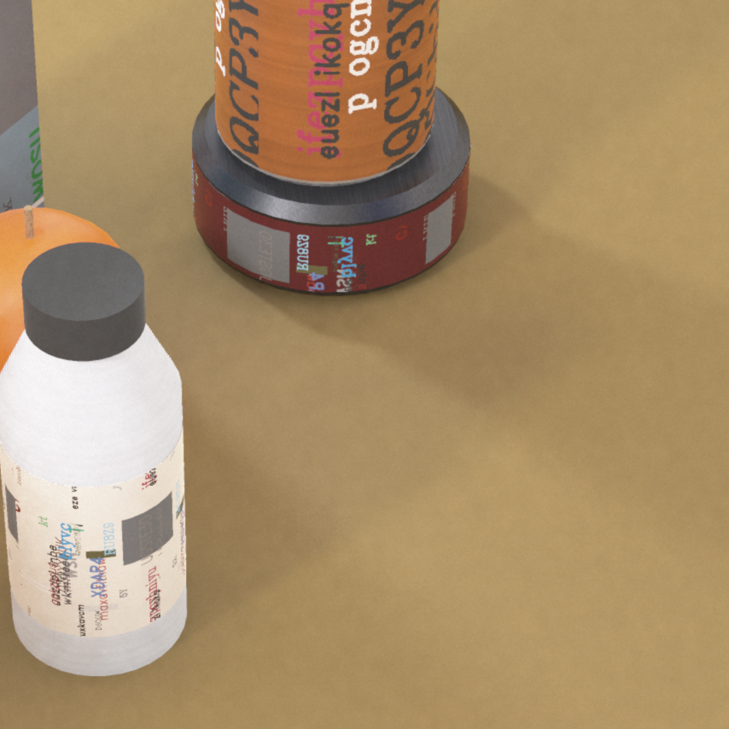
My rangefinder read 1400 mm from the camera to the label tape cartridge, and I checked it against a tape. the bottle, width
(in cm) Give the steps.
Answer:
Depth ≈ 74.5 cm
Opposite edges: (0, 462), (183, 456)
Apparent span = √((183 - 0)² + (462 - 456)²) = 183 px
Focal length ≈ 2950 px
Real span = depth · apparent span / focal length = 74.5 · 183 / 2950 = 4.6 cm
